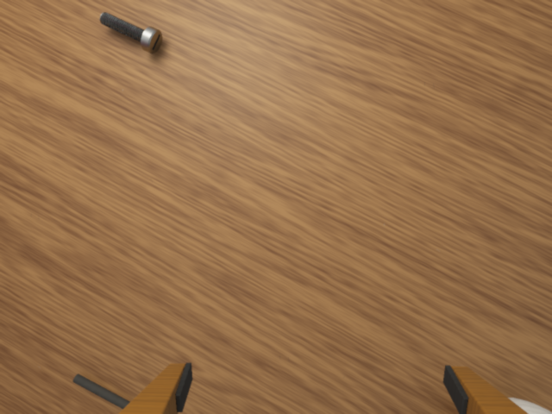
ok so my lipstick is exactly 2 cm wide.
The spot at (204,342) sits 26 cm from the camera.
